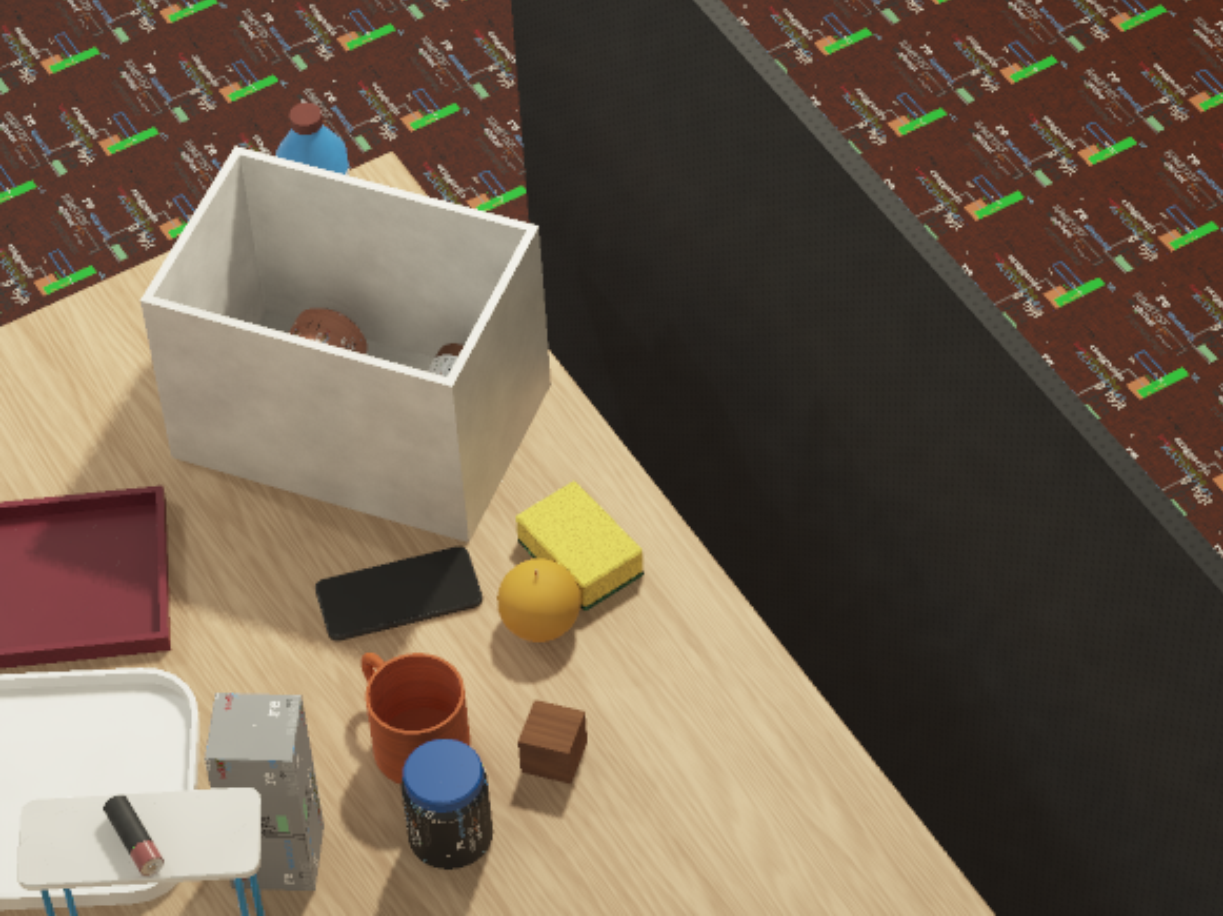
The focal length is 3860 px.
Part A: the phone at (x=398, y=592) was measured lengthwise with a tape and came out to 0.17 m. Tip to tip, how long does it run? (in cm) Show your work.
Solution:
Actual span ≈ 17.0 cm (given)
Answer: 17.0 cm
